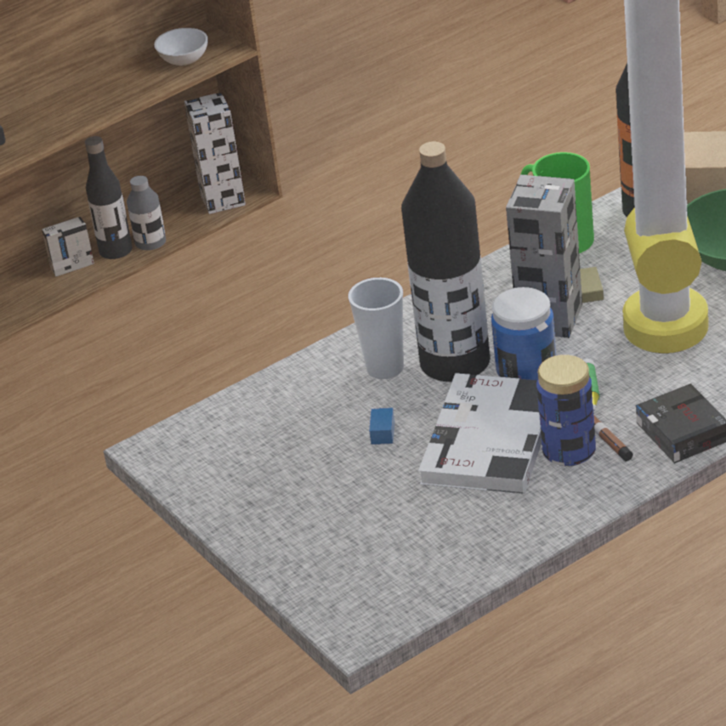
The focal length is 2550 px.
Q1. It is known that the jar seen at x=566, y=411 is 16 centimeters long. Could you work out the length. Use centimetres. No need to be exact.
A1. 16 centimeters

